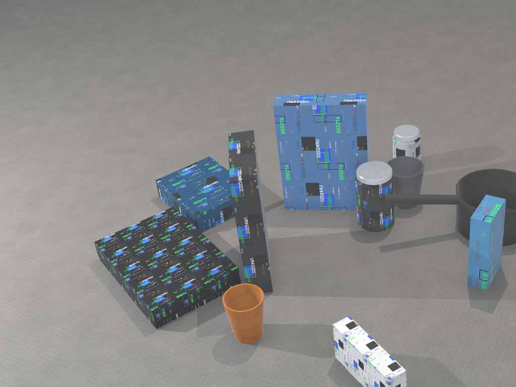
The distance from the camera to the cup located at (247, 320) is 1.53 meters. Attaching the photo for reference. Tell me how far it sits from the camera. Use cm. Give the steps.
Depth = 153.0 cm (from the question)
There's nothing to calculate: the depth is 153.0 cm.
